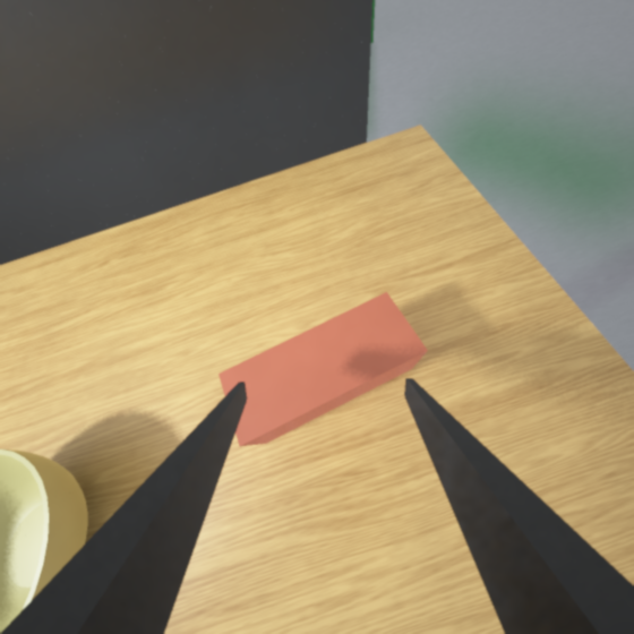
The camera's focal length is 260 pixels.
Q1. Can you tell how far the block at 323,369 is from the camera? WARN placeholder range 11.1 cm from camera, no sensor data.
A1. 18.6 cm, roughly.

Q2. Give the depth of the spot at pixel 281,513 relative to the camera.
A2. I'd say 20.3 cm.

